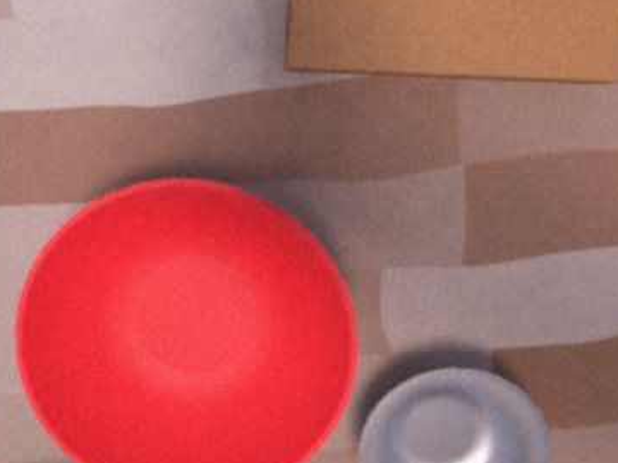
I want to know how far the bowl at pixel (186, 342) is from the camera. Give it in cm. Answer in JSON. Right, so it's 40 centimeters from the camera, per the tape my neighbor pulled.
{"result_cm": 40}
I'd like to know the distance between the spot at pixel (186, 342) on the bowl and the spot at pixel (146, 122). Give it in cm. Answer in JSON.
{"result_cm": 14.5}
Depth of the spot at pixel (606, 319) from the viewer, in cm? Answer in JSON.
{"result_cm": 42.4}
